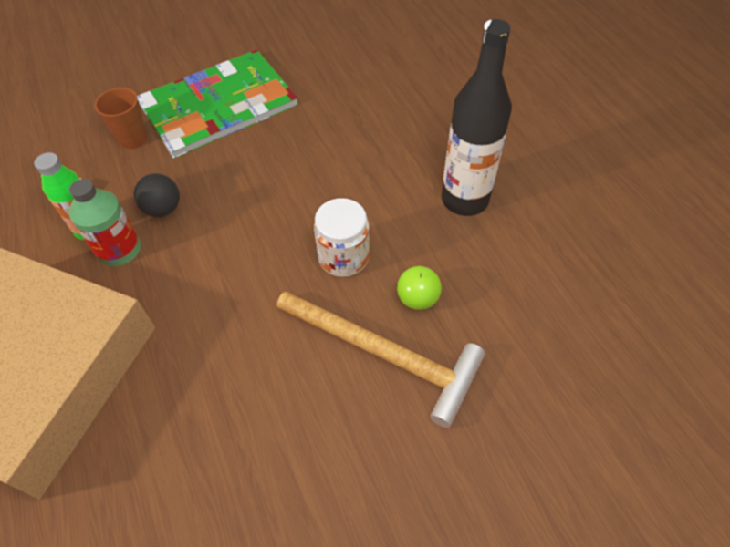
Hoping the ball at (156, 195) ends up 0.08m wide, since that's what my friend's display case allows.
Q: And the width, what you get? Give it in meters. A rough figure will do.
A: ~0.06m
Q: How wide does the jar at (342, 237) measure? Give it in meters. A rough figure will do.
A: ~0.07m
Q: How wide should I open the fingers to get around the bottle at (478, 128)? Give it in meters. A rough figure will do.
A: ~0.07m
